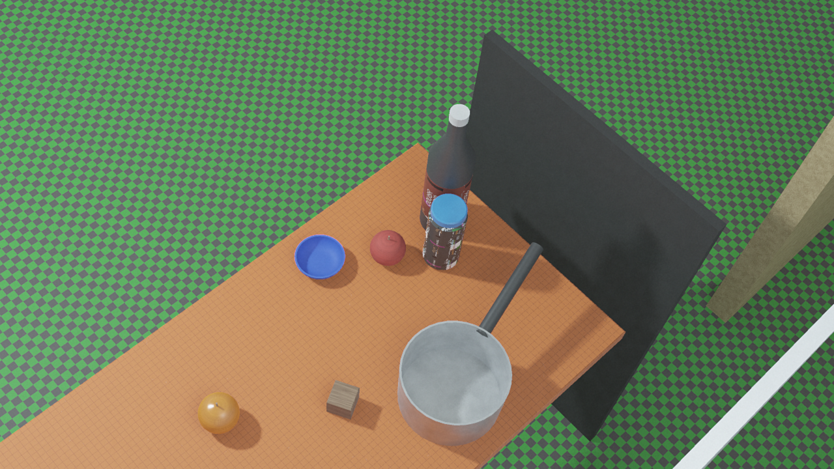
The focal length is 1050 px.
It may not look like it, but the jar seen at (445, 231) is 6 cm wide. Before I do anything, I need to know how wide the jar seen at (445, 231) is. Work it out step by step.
Actual size: about 6.0 cm (as stated)
So the width is 6.0 cm.
